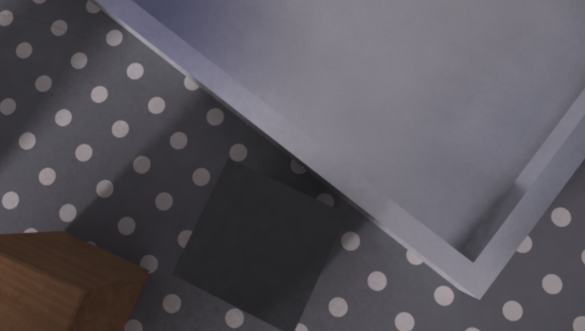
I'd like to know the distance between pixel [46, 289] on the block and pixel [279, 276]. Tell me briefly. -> The 3D distance between pixel [46, 289] on the block and pixel [279, 276] comes to 0.062 m.
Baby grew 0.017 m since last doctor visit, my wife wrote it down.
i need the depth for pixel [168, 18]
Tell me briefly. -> Relative to the camera, pixel [168, 18] sits at a depth of 0.165 m.
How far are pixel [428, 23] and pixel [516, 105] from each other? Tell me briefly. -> Measured point to point, pixel [428, 23] and pixel [516, 105] are 0.044 m apart.
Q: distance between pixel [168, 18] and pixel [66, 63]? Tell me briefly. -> Pixel [168, 18] and pixel [66, 63] are 0.045 m apart.
